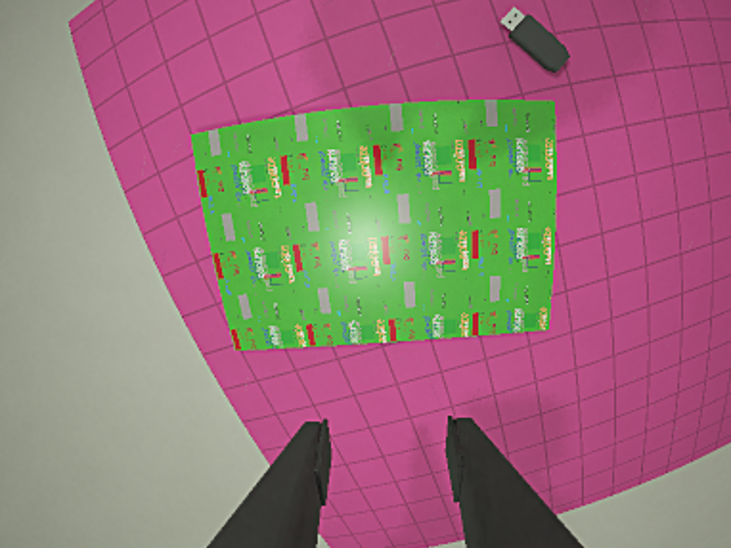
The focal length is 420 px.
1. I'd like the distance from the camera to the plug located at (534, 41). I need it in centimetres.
About 20.8 cm.
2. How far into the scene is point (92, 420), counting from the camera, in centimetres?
About 121.3 cm.
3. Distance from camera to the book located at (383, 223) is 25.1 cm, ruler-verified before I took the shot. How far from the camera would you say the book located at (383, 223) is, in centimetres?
25.1 cm.
